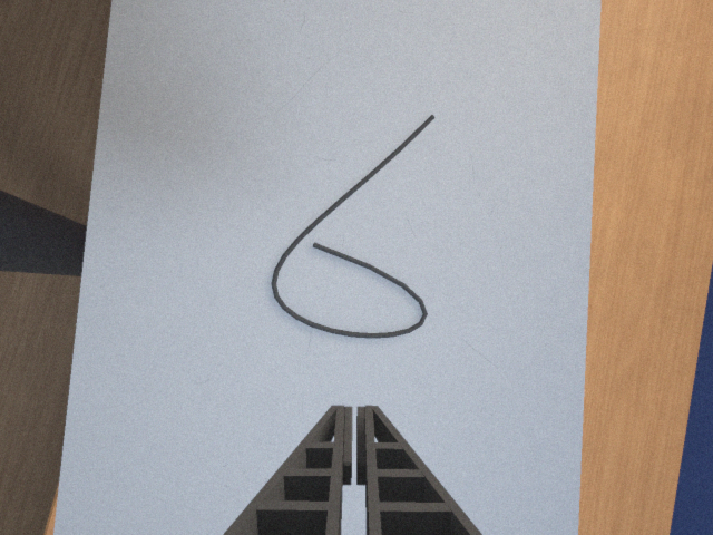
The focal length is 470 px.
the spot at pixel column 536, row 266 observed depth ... 44cm
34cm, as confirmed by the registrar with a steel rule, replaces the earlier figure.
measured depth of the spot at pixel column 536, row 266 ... 34cm
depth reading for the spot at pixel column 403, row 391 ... 31cm
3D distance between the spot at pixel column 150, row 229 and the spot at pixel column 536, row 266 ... 26.1cm
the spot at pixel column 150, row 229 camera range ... 27.4cm
